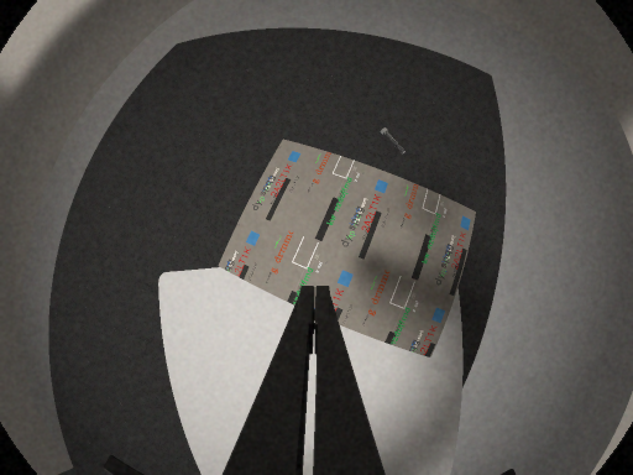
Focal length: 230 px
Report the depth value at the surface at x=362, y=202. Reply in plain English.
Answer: The distance between the lens and the surface at x=362, y=202 is 23 cm.
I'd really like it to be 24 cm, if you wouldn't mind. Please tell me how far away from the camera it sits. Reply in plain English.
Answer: Along the camera's viewing axis, the surface at x=362, y=202 is 23 cm out.
